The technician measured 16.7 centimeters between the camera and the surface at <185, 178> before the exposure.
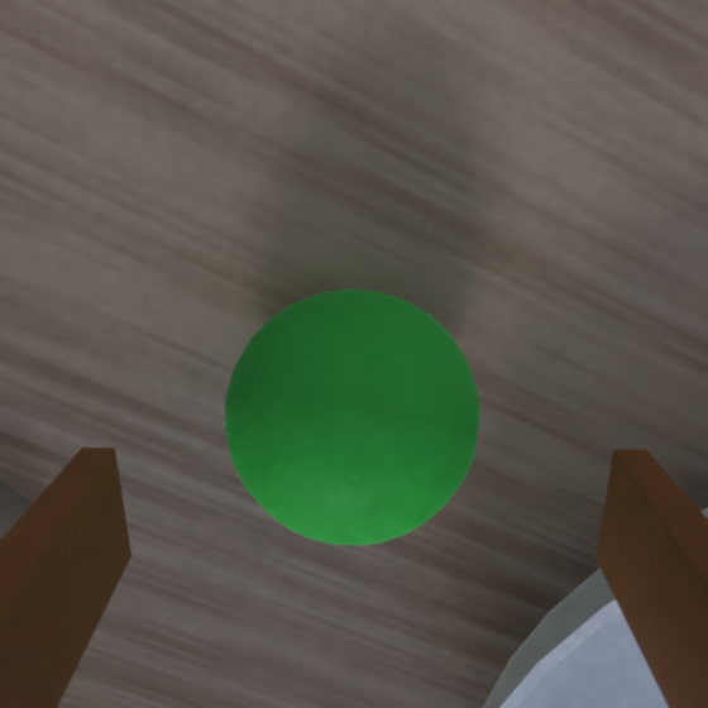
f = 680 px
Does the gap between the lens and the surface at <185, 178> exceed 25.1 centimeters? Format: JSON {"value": false}
